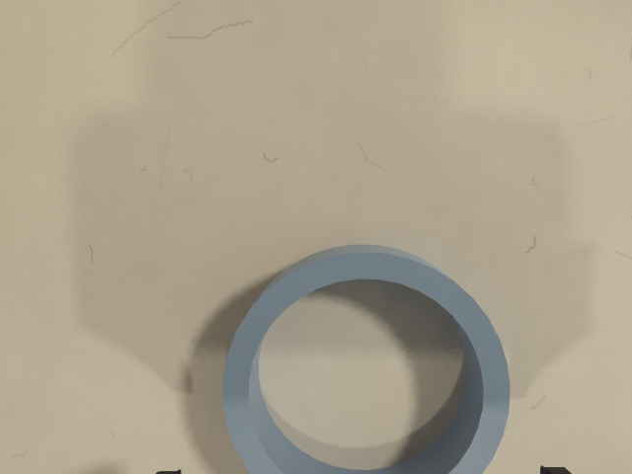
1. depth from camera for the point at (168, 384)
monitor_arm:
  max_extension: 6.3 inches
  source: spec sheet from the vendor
The point at (168, 384) sits about 8.3 inches away.
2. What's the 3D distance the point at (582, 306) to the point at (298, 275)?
About 4.1 inches apart.
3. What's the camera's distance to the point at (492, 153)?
I'd estimate 7.8 inches.
